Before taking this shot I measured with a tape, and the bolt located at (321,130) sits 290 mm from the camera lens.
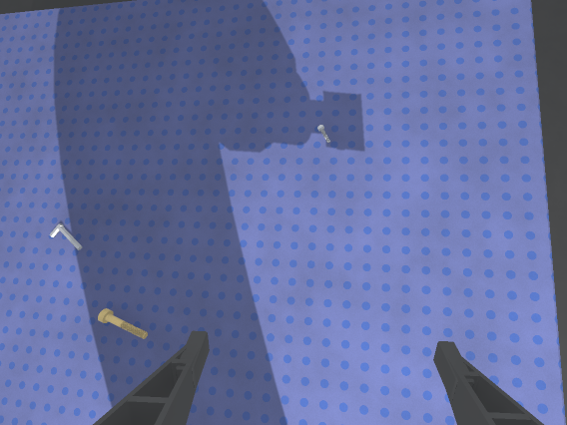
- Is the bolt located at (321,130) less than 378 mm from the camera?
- Yes.
